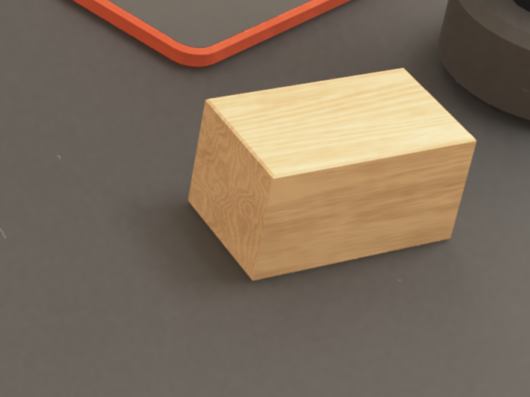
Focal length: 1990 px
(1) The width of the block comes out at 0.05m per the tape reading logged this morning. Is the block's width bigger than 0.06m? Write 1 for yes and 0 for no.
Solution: 0
